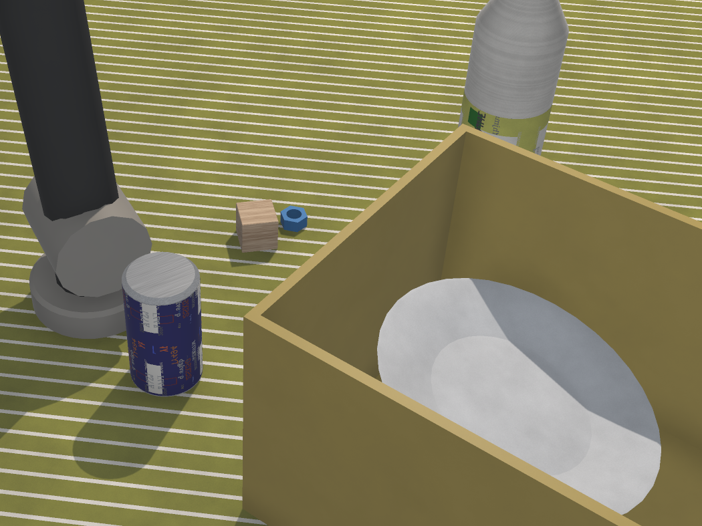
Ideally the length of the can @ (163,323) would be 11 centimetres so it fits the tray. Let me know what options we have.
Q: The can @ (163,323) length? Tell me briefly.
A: 13.2 centimetres.
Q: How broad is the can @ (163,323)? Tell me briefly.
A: About 6.4 centimetres.
